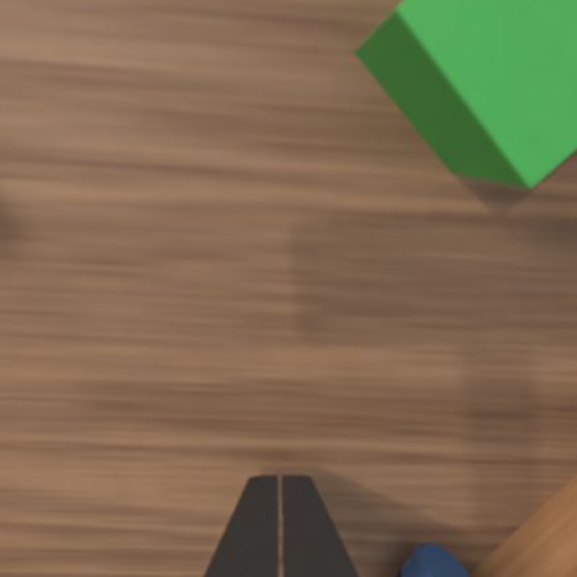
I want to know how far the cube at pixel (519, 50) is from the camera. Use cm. The camera is 5.8 cm from the cube at pixel (519, 50).
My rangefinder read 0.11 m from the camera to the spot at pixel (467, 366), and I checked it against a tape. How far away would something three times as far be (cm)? Going by the figure you gave, it's 33 cm.
